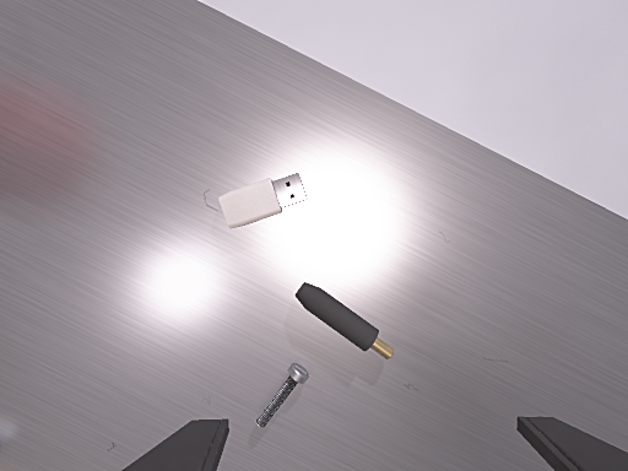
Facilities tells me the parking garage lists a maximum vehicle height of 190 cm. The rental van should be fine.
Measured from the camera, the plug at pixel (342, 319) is 16.1 cm away.
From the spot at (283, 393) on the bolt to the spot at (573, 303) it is 13.3 cm.
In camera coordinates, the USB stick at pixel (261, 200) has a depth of 16.2 cm.
